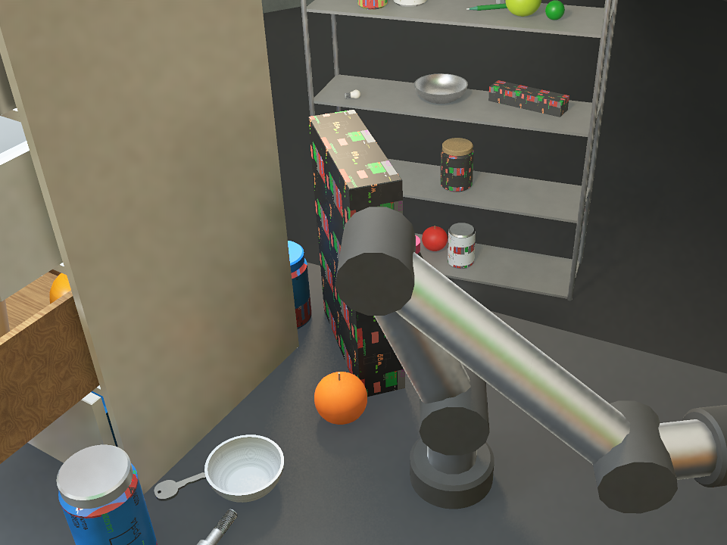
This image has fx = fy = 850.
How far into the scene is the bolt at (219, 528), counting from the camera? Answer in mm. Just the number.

831

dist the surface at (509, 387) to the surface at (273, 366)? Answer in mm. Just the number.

394

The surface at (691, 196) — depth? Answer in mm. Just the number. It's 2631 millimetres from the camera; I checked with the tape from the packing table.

2631

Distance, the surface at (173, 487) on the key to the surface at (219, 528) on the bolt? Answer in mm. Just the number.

85

